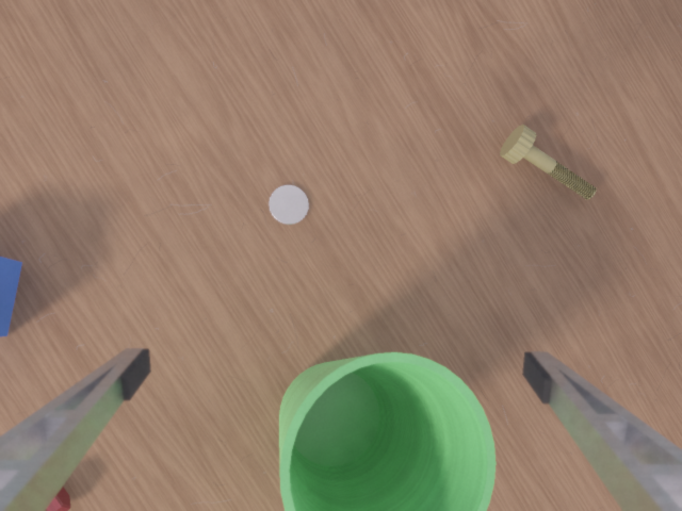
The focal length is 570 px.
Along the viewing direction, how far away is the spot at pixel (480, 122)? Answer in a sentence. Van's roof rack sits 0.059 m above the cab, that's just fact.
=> It's 0.3 m away.
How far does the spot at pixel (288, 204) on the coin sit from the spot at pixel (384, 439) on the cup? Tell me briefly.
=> approx 0.12 m
